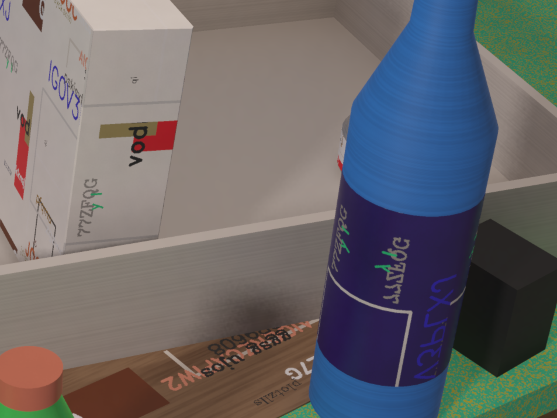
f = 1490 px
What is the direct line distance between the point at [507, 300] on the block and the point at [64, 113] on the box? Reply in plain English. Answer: The distance from the point at [507, 300] on the block to the point at [64, 113] on the box is 27.6 cm.
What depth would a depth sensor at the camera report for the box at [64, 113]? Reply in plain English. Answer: Measured from the camera, the box at [64, 113] is 83 cm away.
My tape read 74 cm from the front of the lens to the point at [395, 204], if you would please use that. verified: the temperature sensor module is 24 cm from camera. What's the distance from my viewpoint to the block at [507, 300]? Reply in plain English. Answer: The camera is separated from the block at [507, 300] by 85.6 cm.
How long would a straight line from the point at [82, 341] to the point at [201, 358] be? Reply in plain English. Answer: A straight line from the point at [82, 341] to the point at [201, 358] would be 7.2 cm long.
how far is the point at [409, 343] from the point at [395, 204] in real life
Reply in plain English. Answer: Measured point to point, the point at [395, 204] and the point at [409, 343] are 8.6 cm apart.
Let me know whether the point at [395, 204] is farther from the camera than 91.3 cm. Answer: no
